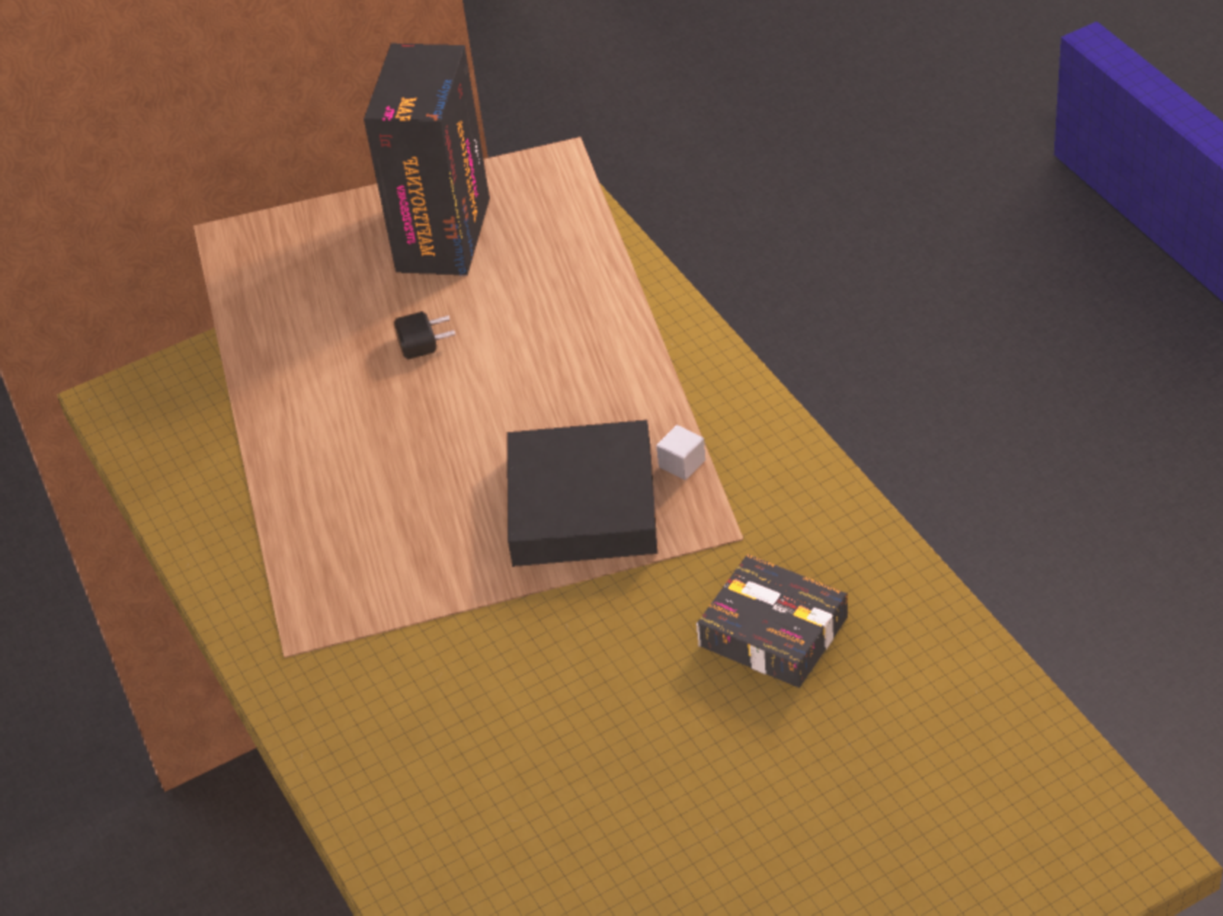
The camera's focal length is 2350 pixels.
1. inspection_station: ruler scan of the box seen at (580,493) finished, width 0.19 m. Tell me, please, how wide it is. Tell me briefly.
The physical width of the box seen at (580,493) comes out to 0.19 m.
